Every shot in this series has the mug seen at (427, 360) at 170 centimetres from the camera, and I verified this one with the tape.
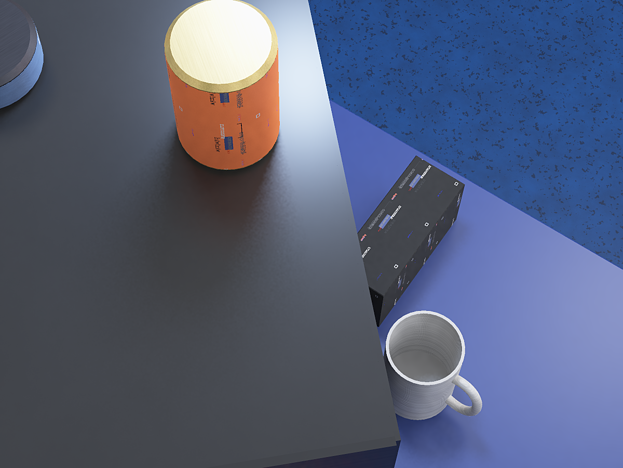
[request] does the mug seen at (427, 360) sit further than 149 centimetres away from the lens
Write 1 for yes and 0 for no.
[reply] 1
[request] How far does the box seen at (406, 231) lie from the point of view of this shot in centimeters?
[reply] roughly 167 centimetres
